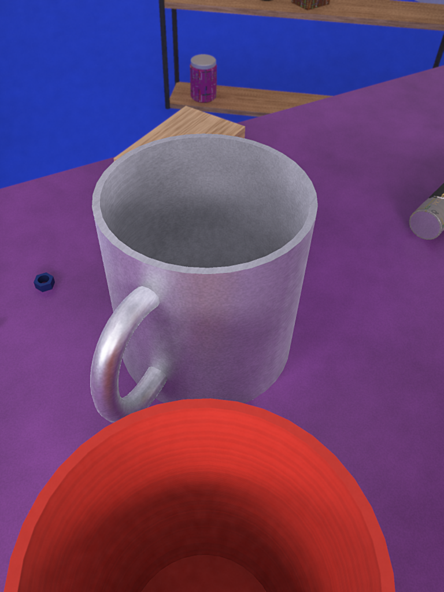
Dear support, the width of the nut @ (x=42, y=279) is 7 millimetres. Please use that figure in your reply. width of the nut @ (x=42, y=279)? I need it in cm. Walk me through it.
Physical size = 0.7 cm (as stated)
There's nothing to calculate: the width is 0.7 cm.
